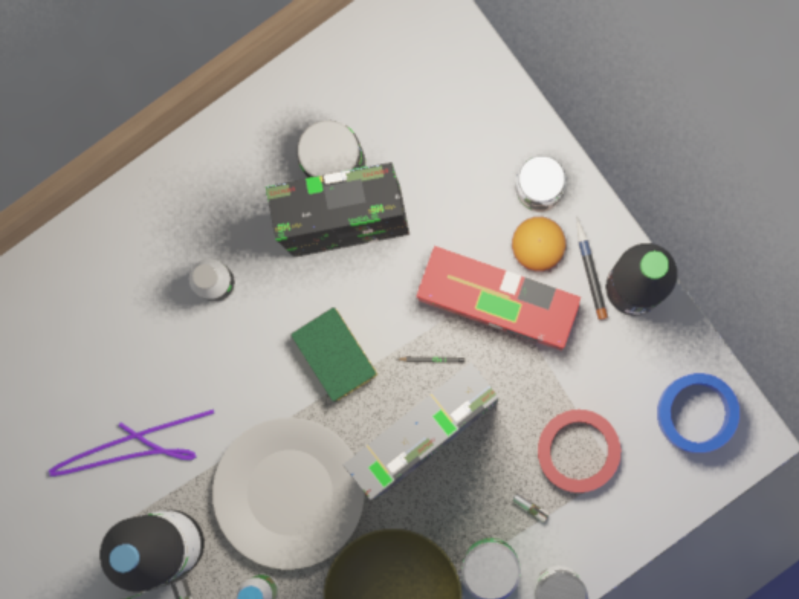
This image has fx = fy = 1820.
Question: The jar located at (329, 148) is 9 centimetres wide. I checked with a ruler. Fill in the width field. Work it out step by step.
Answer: Actual size = 9.0 cm (from the question)
Answer: 9.0 cm
